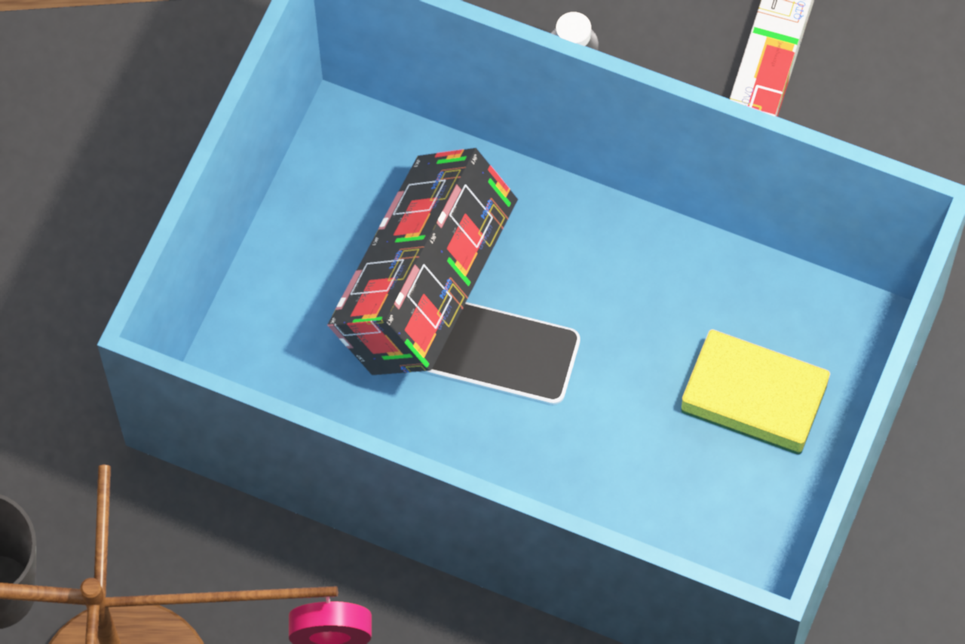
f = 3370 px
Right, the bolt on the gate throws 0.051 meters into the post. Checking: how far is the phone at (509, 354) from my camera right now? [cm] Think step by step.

Real size ≈ 11.1 cm
Opposite edges: (448, 338), (571, 369)
Size in the image = √((571 − 448)² + (369 − 338)²) = 127 px
Distance = focal length × real size ÷ size in the image = 3370 × 11.1 ÷ 127 = 294.5 cm
